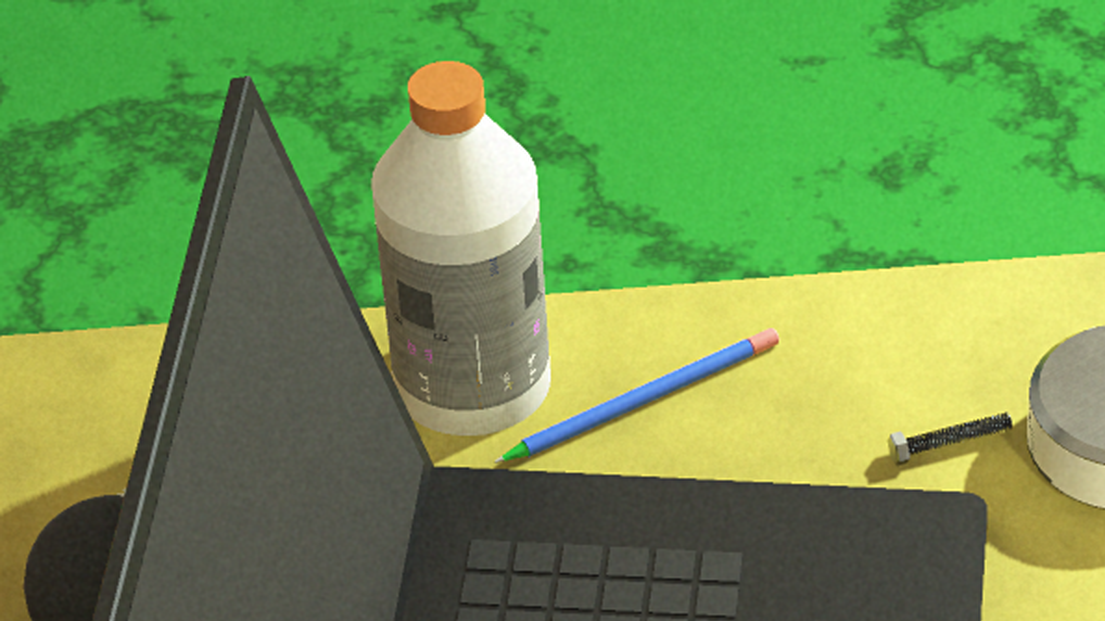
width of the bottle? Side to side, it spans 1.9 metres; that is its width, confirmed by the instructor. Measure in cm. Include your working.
1.9 metres can't be right, so I'll go by the picture.
Depth ≈ 170.2 cm
Edges: (381, 256), (539, 240)
Apparent size = √((539 - 381)² + (256 - 240)²) = 159 px
Focal length ≈ 4170 px
True size = depth · apparent size / focal length = 170.2 · 159 / 4170 = 6.5 cm
